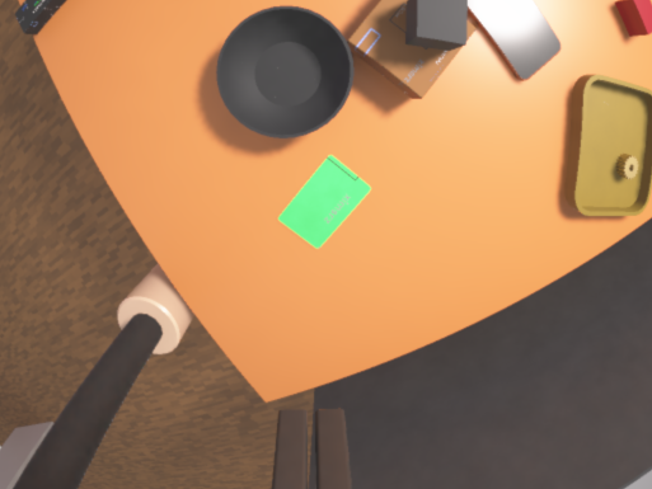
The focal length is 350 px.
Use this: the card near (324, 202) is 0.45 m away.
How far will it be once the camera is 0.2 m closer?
That would be 0.25 m.
